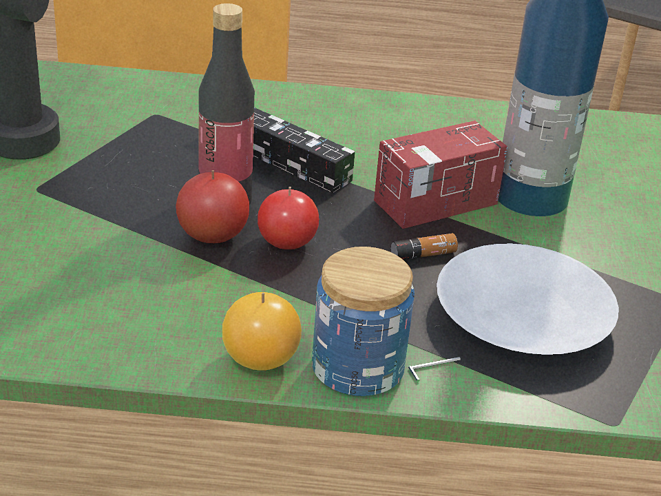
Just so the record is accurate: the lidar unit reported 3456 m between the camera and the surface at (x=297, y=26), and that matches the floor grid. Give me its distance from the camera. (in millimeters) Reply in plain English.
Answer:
That 3456 m doesn't fit this picture. I'd estimate 3456mm.
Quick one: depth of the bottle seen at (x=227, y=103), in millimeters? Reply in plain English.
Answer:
The depth is 1197mm.
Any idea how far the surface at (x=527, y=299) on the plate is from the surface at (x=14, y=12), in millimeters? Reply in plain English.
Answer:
Somewhere around 634mm.
